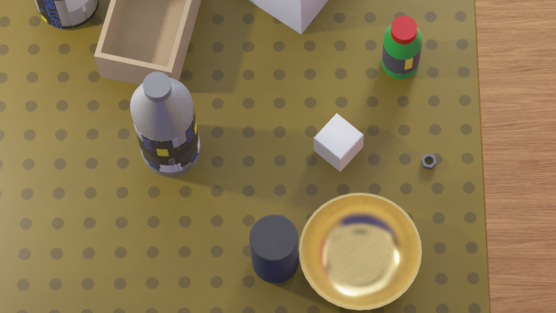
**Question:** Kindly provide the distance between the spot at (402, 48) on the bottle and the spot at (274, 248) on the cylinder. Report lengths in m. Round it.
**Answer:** Close to 0.3 meters.

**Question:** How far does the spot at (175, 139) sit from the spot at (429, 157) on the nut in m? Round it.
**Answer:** It comes to 0.3 meters.

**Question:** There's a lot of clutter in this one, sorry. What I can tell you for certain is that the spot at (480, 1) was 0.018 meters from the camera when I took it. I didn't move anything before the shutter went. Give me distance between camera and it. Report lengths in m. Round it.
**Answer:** 0.018 meters can't be right. It looks like about 2.9 meters.

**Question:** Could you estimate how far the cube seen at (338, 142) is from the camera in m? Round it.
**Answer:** Roughly 2 meters from the viewpoint.

